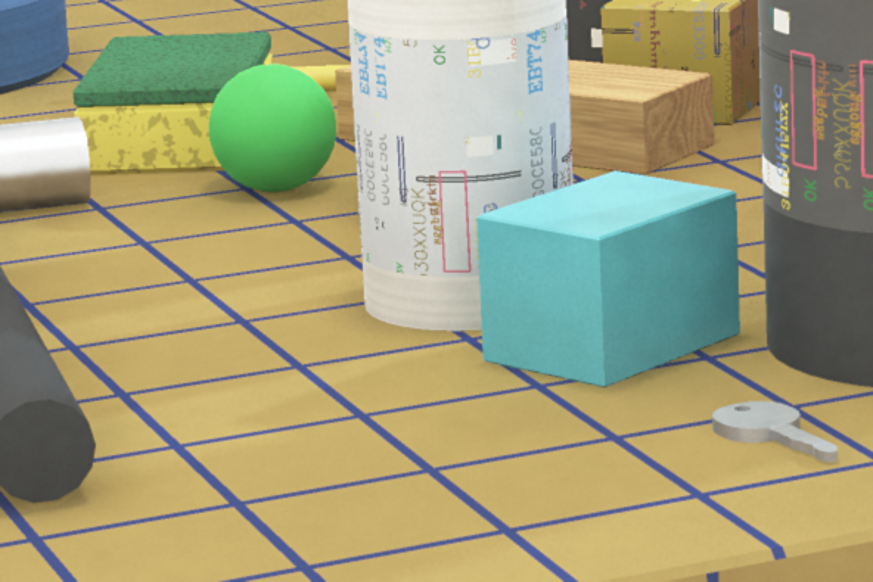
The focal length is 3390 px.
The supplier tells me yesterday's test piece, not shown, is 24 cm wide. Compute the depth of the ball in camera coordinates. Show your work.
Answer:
Physical size: about 3.9 cm
Edge pixels: (210, 128), (335, 128)
Apparent size = 335 - 210 = 125 px
Distance from the camera = focal length * physical size / apparent size = 3390 * 3.9 / 125 = 105.8 cm
